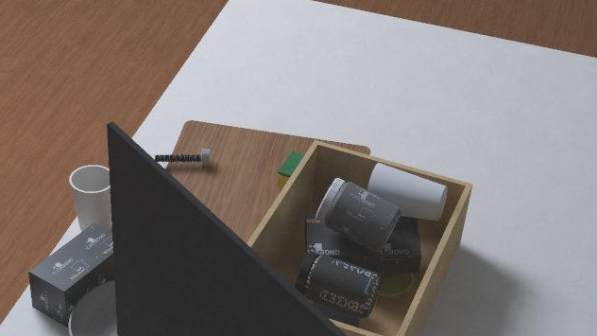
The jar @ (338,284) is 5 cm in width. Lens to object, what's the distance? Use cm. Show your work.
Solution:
Physical size = 5.0 cm (as stated)
Edge pixels: (329, 307), (345, 262)
Apparent size = sqrt((345 - 329)^2 + (307 - 262)^2) = 48 px
Focal length ≈ 1160 px
Distance from the camera = focal length * physical size / apparent size = 1160 * 5.0 / 48 = 120.8 cm
